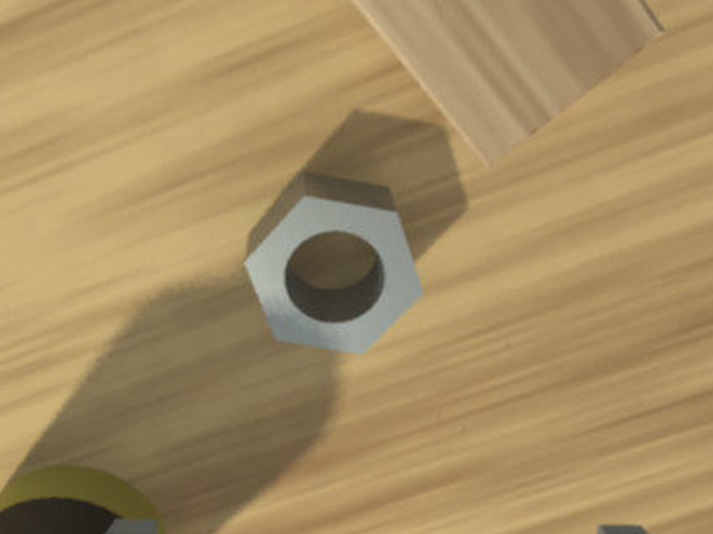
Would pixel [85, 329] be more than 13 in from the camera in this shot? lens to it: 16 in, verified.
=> Yes.
